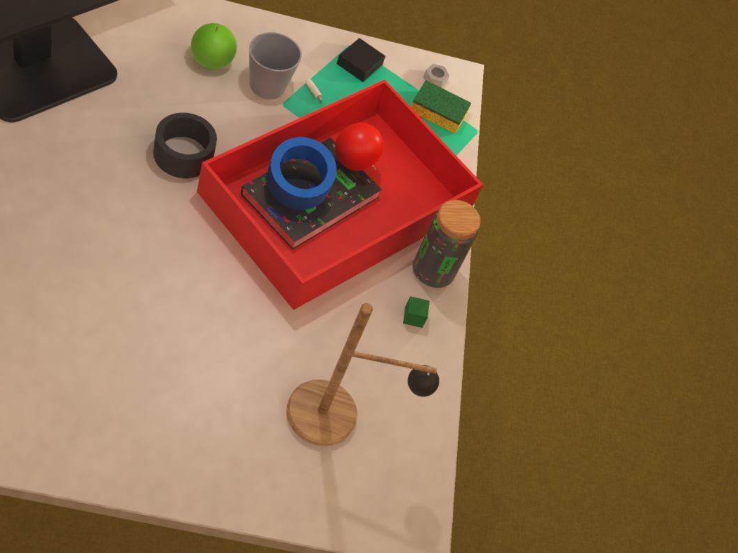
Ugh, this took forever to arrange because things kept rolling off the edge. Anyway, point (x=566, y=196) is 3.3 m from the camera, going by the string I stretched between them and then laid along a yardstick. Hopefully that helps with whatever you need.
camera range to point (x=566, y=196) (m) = 3.3
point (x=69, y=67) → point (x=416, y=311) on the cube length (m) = 0.8
